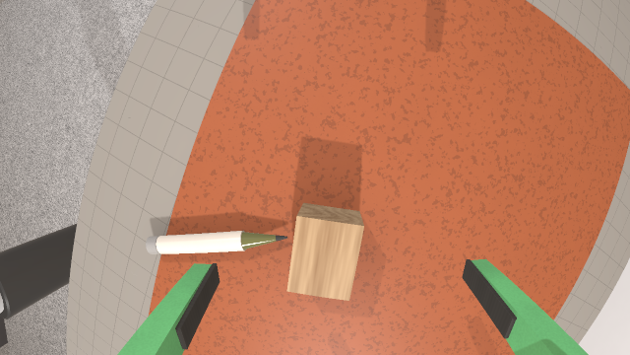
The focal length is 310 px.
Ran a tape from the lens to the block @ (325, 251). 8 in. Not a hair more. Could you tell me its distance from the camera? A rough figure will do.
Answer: 8 in
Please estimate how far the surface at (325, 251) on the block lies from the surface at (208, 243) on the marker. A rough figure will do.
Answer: Approx. 4 in
